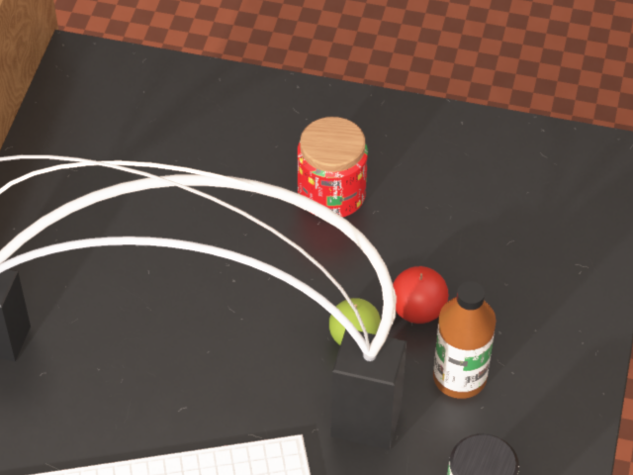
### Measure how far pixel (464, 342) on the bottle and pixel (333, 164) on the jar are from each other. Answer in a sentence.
It comes to 30 centimeters.

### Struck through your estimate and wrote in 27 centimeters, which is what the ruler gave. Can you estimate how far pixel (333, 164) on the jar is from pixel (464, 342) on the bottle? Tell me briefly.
27 centimeters

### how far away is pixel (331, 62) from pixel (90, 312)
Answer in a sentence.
I get 113 centimeters.

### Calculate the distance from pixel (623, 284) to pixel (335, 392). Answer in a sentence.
I get 38 centimeters.

